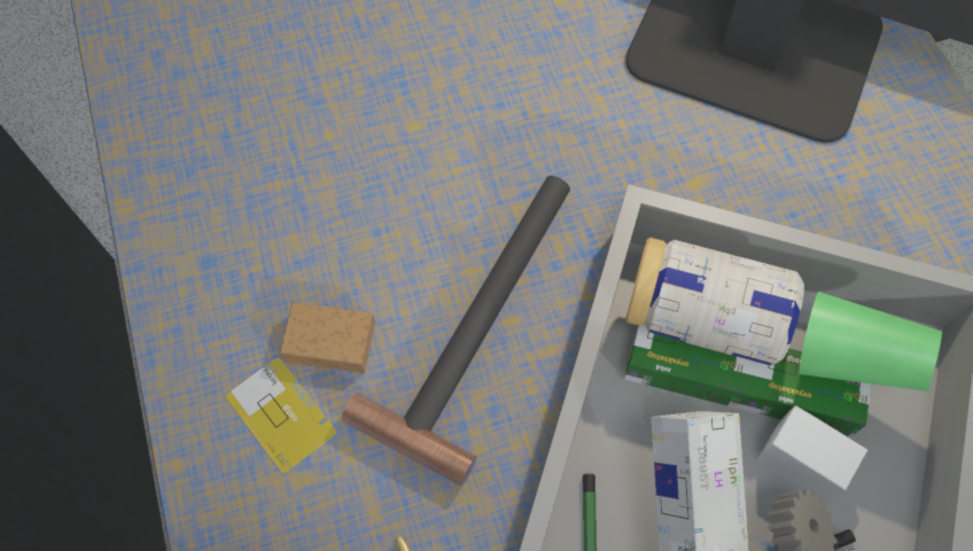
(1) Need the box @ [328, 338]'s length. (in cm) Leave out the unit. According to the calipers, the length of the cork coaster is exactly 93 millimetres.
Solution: 7.2
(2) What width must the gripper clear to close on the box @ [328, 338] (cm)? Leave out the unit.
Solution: 4.9
